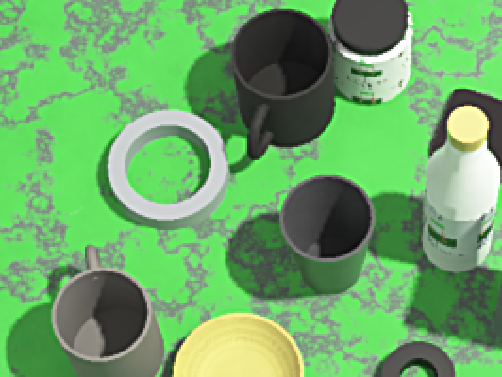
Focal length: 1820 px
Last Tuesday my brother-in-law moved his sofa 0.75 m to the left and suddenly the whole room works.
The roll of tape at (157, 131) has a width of 0.1 m.
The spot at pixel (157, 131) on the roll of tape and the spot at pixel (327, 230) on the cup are 0.2 m apart.
